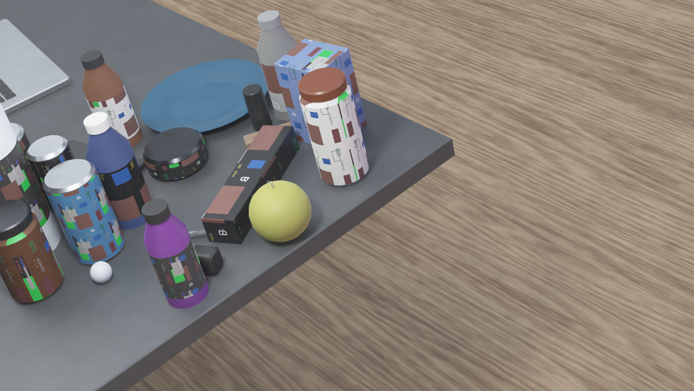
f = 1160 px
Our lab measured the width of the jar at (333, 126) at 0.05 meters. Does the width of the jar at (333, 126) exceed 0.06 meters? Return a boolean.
false
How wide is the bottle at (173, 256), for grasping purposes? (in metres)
0.04 meters
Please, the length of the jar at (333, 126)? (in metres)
0.12 meters
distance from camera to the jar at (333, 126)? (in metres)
1.14 meters
